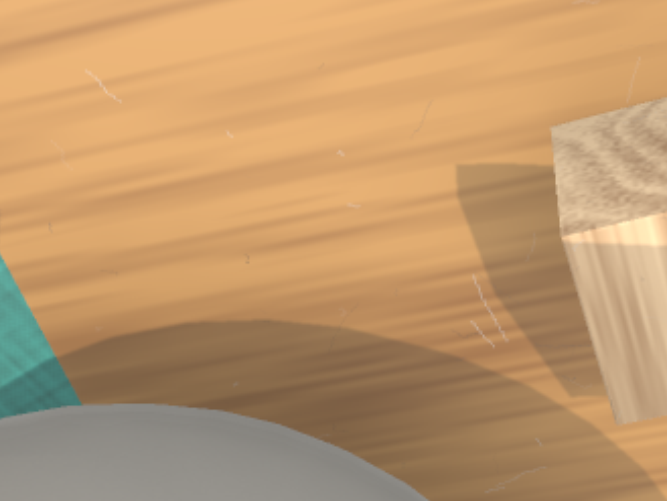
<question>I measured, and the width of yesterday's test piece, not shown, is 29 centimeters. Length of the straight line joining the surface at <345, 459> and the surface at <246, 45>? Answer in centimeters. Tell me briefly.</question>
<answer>It's about 7 centimeters.</answer>
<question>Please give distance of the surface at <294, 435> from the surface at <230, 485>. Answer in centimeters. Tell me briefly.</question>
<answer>Around 2.9 centimeters, point to point.</answer>
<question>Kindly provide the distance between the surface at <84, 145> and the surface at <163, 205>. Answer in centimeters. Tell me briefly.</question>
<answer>Estimated: 1.7 centimeters.</answer>
